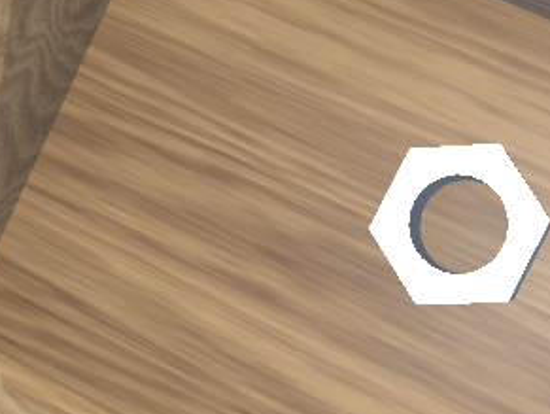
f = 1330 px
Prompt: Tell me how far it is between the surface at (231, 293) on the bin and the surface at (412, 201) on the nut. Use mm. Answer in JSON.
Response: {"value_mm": 61}

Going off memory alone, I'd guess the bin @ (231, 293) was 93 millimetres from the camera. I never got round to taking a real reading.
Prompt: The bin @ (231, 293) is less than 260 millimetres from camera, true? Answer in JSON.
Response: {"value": false}

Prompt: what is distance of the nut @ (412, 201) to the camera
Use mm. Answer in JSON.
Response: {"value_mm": 328}

